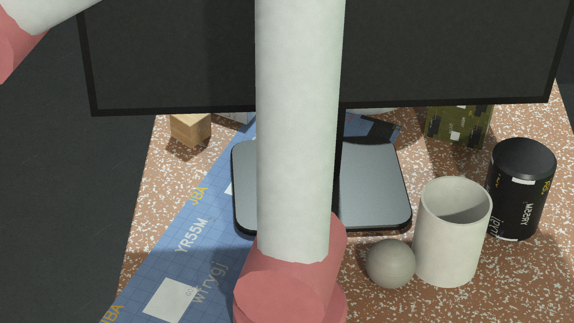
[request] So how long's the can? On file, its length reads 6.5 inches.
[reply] 6.5 inches
